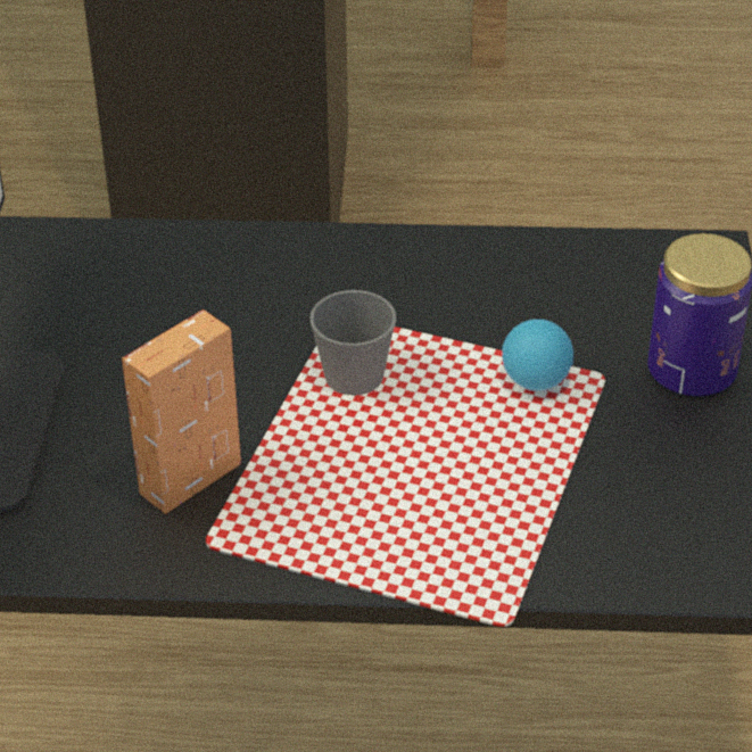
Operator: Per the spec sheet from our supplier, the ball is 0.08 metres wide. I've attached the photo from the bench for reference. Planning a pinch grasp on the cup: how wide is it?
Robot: Roughly 0.08 metres.
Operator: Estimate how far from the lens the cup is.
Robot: Roughly 2.15 metres.
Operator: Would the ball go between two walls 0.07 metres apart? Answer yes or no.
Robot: No.
